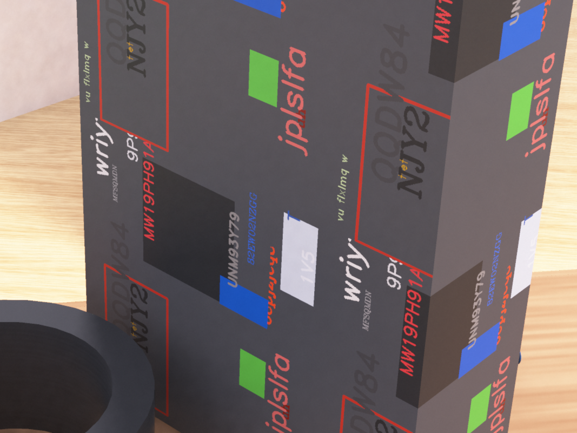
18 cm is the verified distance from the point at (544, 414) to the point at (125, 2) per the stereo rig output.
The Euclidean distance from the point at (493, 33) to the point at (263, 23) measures 6 cm.
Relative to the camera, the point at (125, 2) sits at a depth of 38 cm.
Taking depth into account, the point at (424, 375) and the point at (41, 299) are 221 cm apart.
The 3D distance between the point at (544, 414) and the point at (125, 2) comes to 18 cm.
